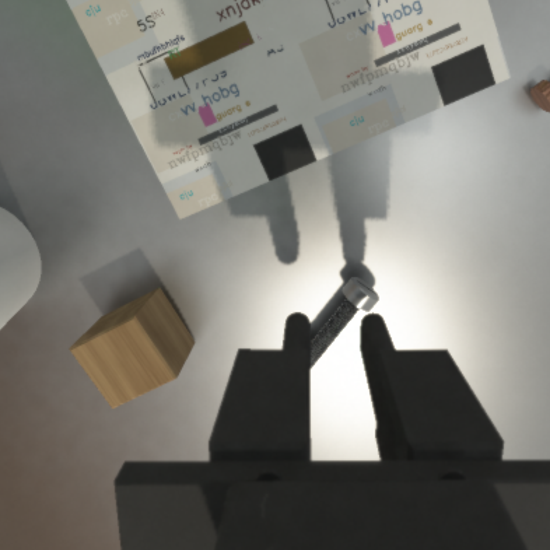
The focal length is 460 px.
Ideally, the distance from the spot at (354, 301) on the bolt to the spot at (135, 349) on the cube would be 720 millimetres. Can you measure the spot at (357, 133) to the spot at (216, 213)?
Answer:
approx. 68 millimetres
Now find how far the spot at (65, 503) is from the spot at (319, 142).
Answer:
approx. 223 millimetres
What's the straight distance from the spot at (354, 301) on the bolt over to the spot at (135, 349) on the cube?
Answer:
approx. 88 millimetres
